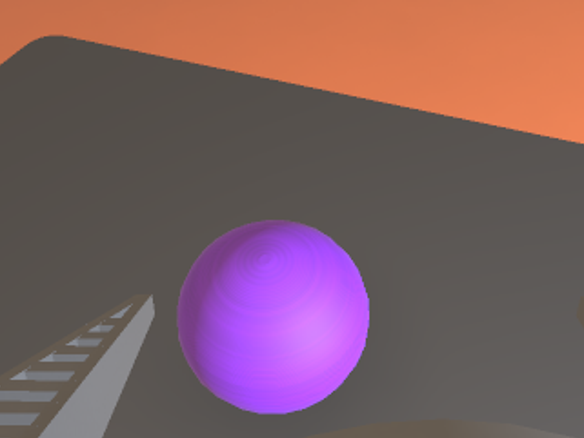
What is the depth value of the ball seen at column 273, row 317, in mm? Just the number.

149

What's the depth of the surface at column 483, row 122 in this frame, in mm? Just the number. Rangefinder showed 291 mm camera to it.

291

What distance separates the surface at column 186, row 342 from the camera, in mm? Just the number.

163

